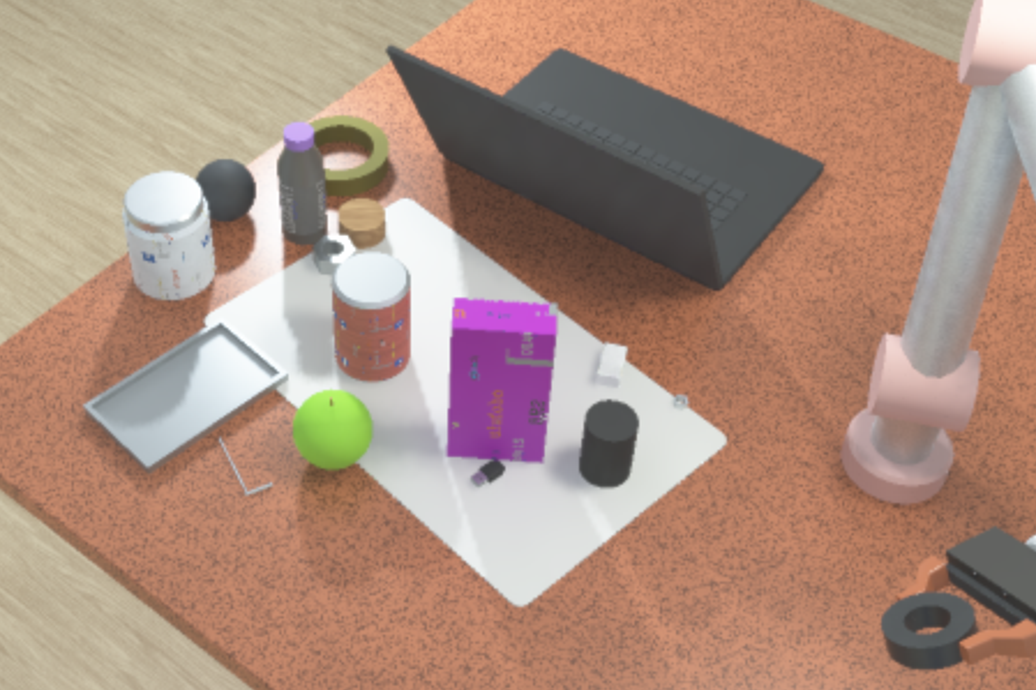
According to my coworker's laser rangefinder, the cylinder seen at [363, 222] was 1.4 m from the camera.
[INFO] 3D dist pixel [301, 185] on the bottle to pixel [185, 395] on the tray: 0.2 m.
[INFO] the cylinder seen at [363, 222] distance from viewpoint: 1.4 m.
